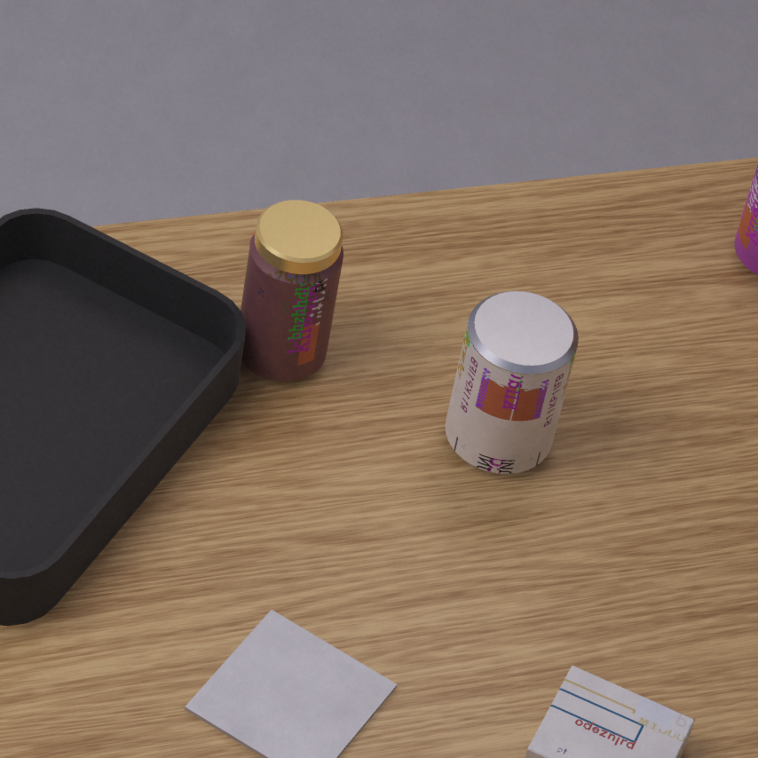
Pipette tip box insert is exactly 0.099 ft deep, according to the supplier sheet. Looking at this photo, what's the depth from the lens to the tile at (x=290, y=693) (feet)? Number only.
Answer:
6.4
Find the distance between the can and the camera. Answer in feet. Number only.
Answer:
6.7
